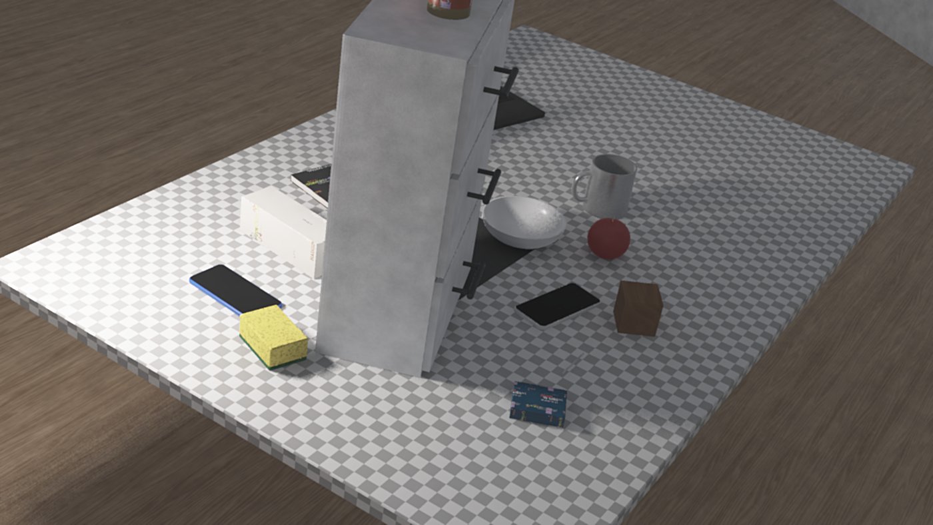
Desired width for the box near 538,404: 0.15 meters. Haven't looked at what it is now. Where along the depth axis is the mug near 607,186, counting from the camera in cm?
228 cm

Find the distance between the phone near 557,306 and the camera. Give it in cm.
202 cm

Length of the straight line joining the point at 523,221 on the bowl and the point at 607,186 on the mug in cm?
18 cm

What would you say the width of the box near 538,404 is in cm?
8 cm

